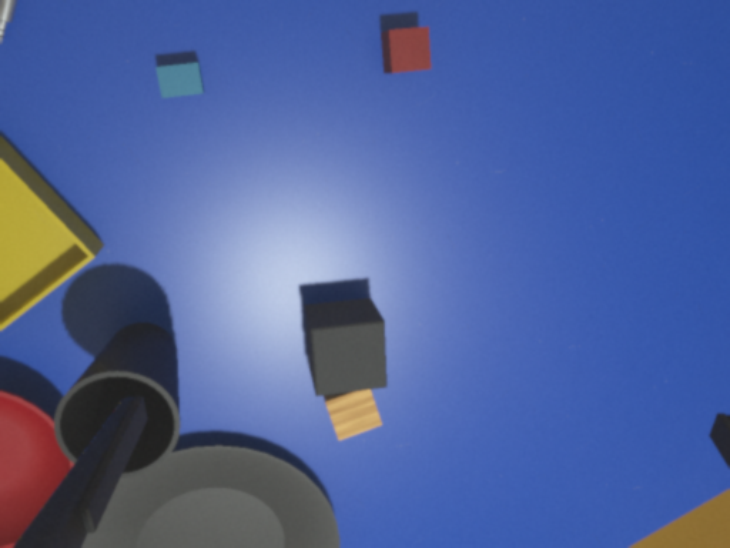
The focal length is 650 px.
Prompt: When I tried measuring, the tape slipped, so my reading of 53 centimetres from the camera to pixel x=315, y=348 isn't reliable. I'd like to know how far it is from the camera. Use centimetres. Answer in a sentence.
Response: Pixel x=315, y=348 is at a depth of 43 centimetres.

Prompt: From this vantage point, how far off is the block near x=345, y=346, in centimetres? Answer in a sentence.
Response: The camera is separated from the block near x=345, y=346 by 43 centimetres.

